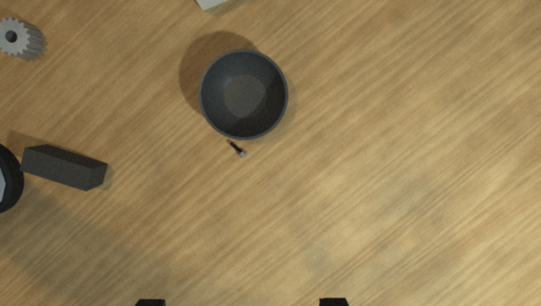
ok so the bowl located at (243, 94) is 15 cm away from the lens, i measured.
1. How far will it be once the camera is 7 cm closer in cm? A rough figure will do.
8 cm
